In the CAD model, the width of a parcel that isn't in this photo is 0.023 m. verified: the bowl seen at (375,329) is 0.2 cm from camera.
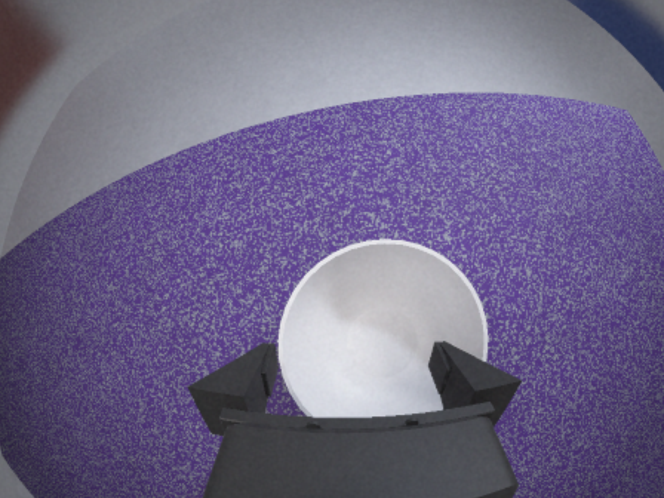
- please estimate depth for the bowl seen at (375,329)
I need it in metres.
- It looks closer to 0.2 m, so I'd double-check that 0.2 cm.
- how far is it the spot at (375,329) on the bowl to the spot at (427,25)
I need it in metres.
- About 2.073 m
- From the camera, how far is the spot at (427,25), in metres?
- About 1.321 m
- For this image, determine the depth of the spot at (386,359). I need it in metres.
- About 0.191 m
